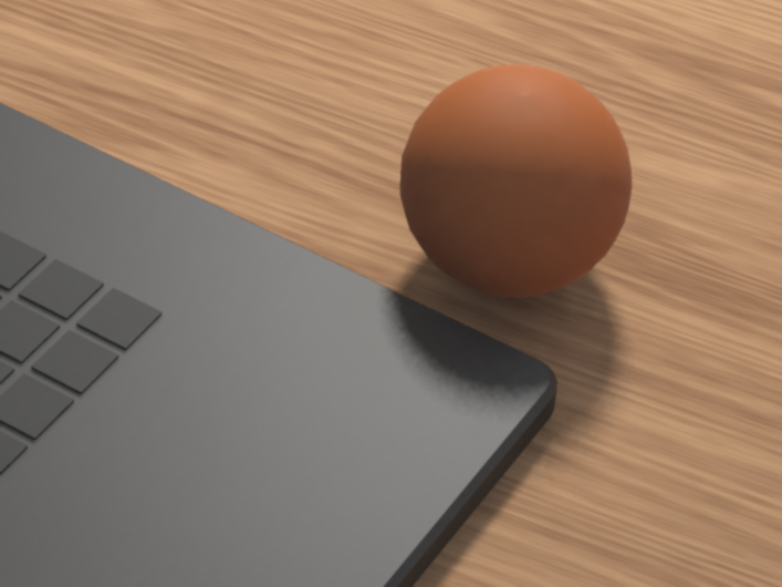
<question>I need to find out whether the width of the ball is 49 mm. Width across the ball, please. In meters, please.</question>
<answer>0.062</answer>
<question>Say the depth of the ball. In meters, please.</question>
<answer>0.69</answer>
